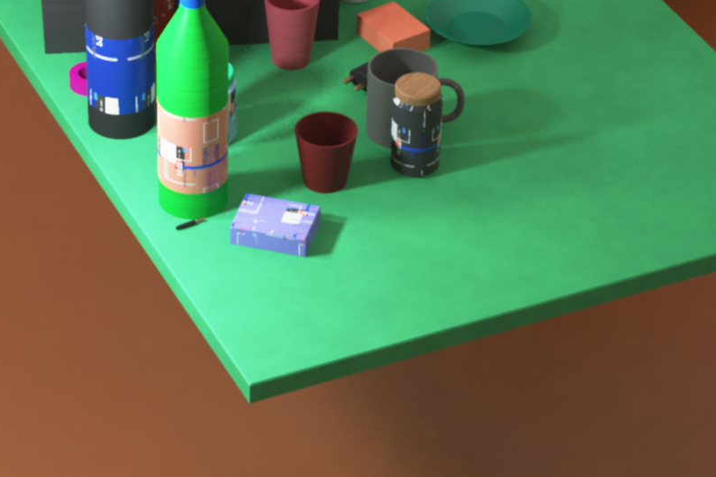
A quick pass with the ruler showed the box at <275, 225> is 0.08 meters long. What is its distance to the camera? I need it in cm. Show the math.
Actual span ~ 8.0 cm (from the question)
Opposite edges: (234, 217), (315, 232)
Span in the image = sqrt((315 - 234)**2 + (232 - 217)**2) = 82 px
Focal length ~ 2990 px
Distance = focal length * actual span / span in the image = 2990 * 8.0 / 82 = 291.7 cm
